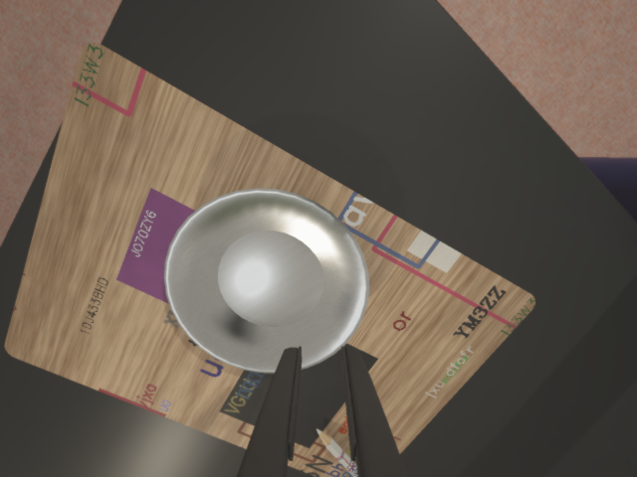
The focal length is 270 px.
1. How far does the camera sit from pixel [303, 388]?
About 0.247 meters.
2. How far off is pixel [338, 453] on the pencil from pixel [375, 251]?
About 0.205 meters.
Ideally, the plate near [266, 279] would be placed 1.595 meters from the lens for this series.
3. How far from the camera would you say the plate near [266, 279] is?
About 0.21 meters.
